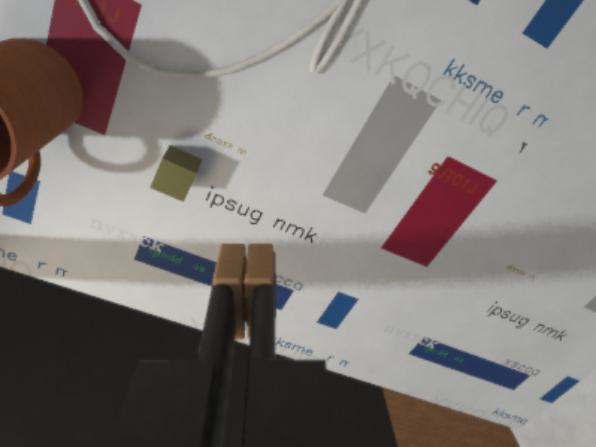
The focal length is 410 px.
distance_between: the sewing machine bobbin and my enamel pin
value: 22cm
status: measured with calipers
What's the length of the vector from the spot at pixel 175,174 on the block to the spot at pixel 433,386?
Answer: 48cm
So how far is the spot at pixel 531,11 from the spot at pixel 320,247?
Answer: 29cm
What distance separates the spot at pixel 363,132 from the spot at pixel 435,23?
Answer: 11cm
